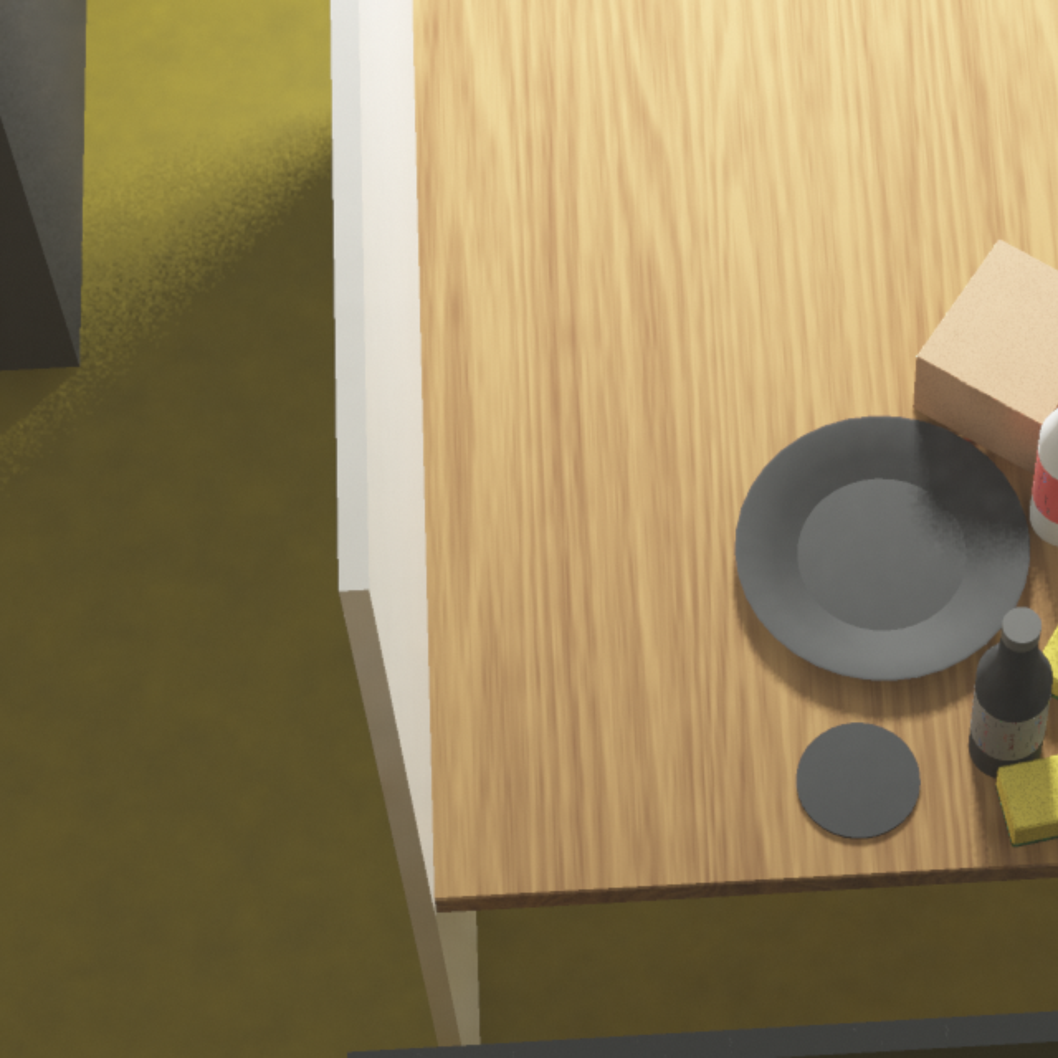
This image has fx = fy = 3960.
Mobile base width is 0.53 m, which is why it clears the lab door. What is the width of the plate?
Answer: Somewhere near 0.24 m.
